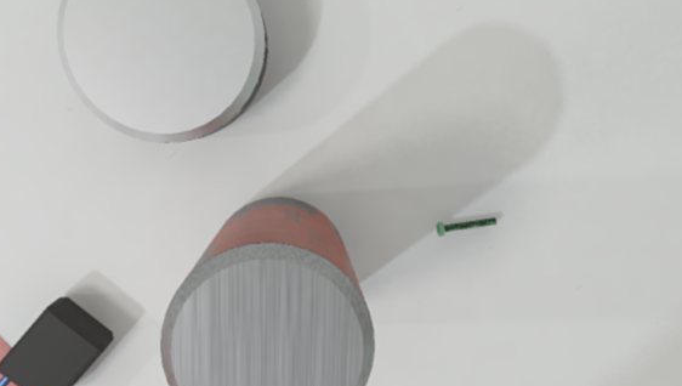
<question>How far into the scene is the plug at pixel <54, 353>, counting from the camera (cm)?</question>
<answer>Maybe 28 cm.</answer>
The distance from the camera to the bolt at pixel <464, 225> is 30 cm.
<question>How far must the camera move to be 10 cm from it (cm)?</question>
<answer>That would be 20 cm.</answer>
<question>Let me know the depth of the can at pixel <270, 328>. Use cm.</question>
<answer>The camera is 18 cm from the can at pixel <270, 328>.</answer>
